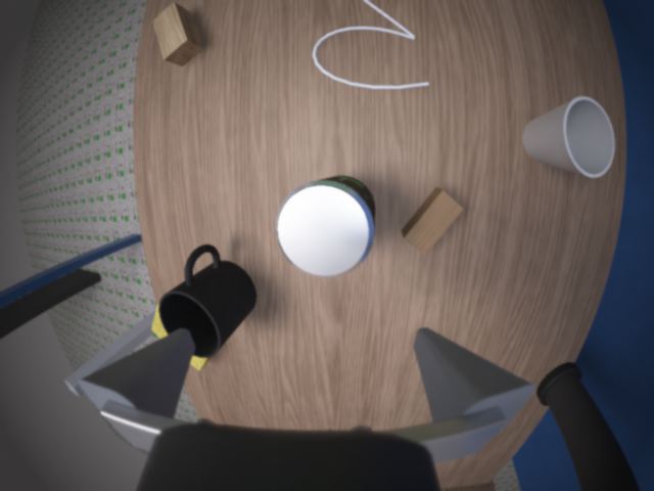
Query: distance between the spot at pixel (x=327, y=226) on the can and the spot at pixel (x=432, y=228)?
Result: 0.119 m
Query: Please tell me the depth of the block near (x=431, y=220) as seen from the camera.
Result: 0.249 m
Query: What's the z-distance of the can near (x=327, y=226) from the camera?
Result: 0.191 m
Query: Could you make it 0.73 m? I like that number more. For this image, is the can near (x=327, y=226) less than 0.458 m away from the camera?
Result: yes
